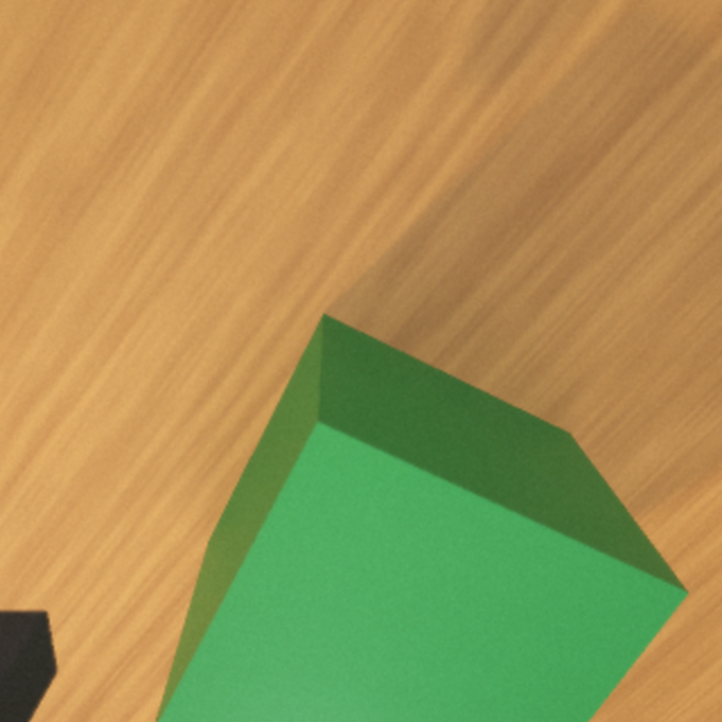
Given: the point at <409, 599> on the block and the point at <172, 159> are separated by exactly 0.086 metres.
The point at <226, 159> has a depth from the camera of 0.137 metres.
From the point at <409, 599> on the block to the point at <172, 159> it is 0.086 metres.
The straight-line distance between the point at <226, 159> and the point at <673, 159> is 0.079 metres.
